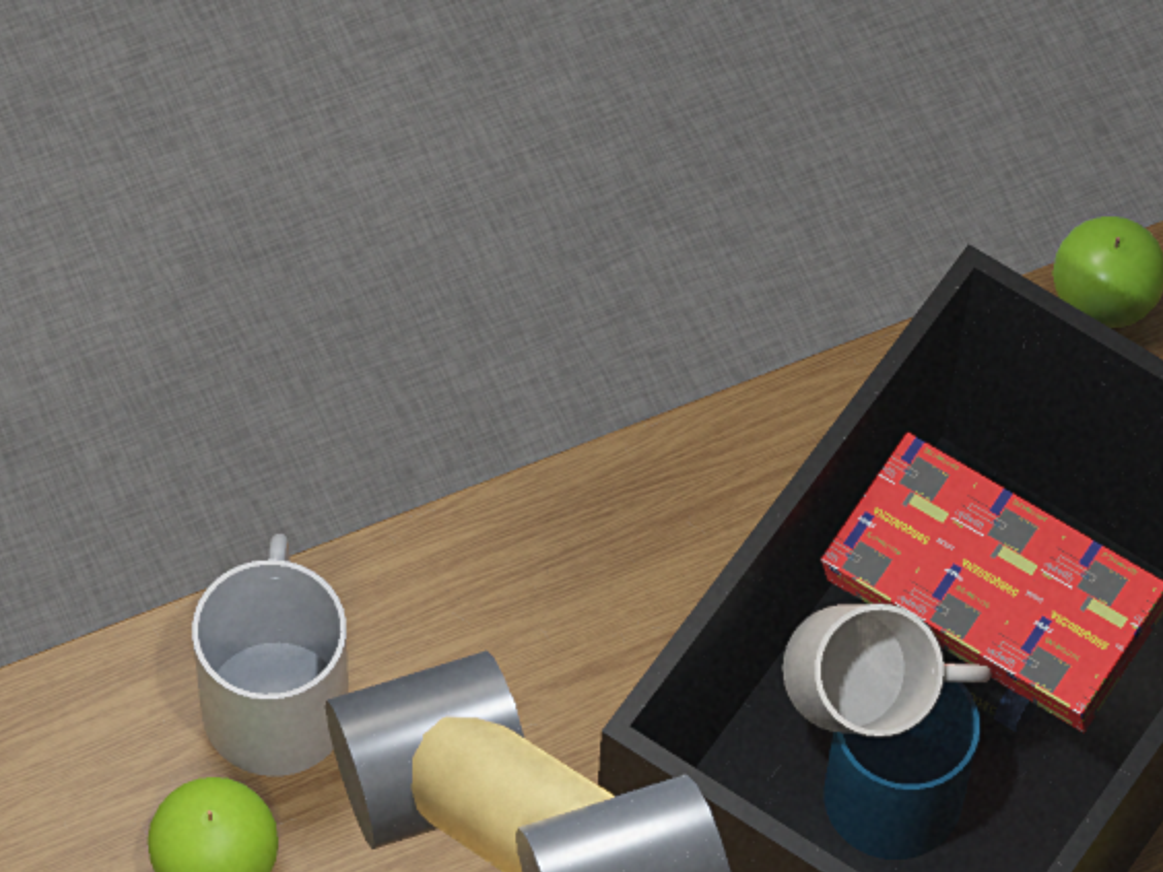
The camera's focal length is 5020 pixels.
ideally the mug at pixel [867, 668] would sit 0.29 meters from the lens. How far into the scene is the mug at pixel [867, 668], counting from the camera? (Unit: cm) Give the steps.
Physical size ≈ 11.7 cm
Edge pixels: (784, 669), (988, 669)
Size in the image = 988 - 784 = 204 px
Depth = focal length * physical size / size in the image = 5020 * 11.7 / 204 = 287.9 cm
